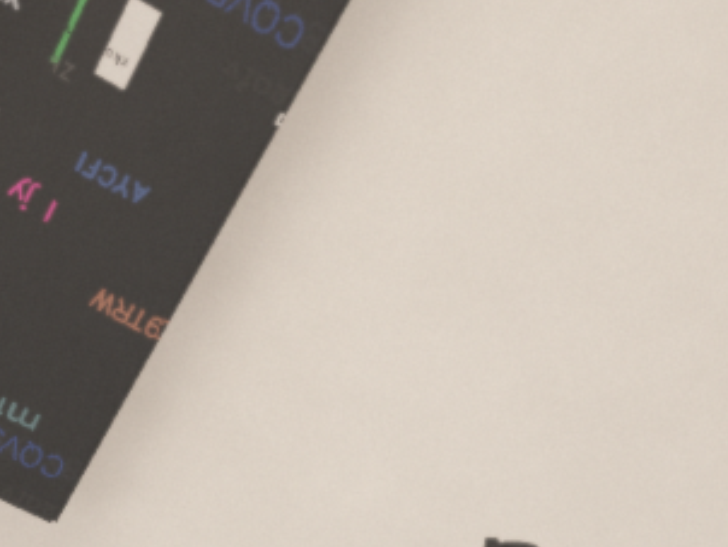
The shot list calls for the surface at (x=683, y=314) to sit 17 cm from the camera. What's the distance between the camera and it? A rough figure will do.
about 18 cm
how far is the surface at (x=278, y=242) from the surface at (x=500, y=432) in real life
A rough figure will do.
about 6 cm
